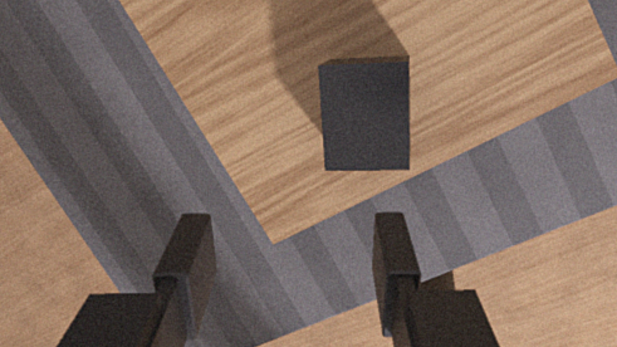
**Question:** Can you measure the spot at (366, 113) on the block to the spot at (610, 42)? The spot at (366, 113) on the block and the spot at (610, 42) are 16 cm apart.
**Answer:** 16 cm

